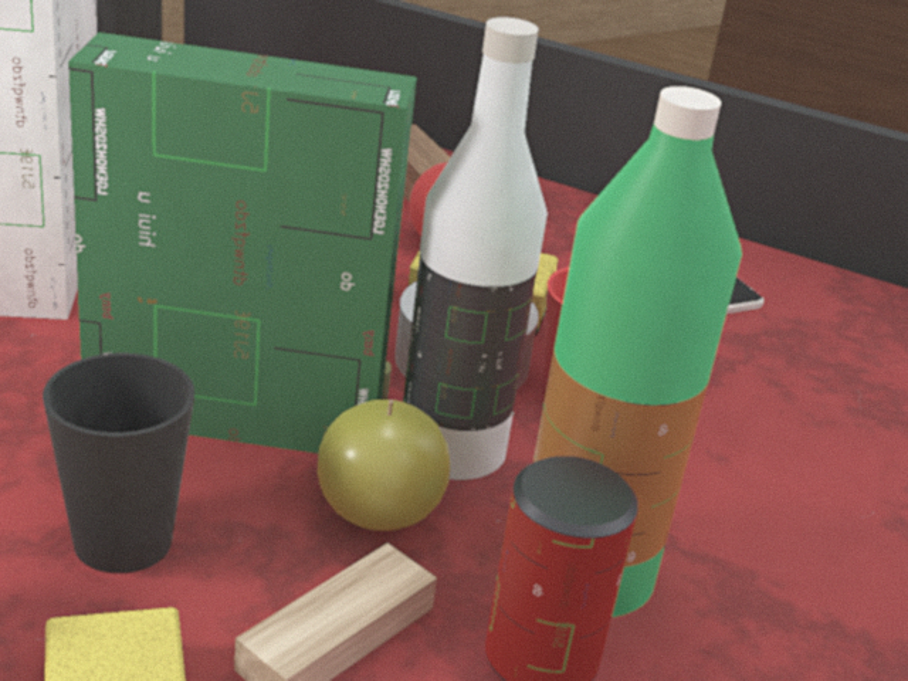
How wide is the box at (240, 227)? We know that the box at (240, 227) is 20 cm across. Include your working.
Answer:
True span = 20.0 cm (from the question)
So the width is 20.0 cm.
